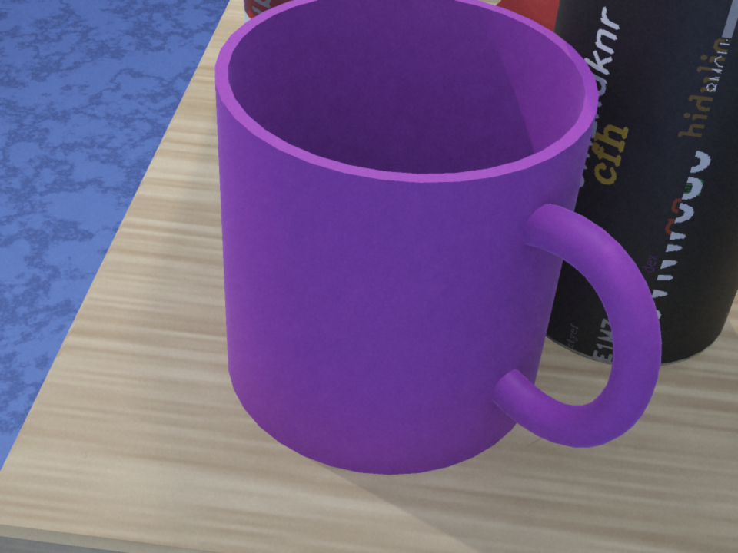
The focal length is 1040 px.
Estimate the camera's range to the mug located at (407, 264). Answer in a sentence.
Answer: It's about 22.1 cm away.
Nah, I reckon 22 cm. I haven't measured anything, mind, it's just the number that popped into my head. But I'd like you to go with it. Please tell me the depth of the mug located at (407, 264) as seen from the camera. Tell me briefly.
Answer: Approximately 22.1 cm.
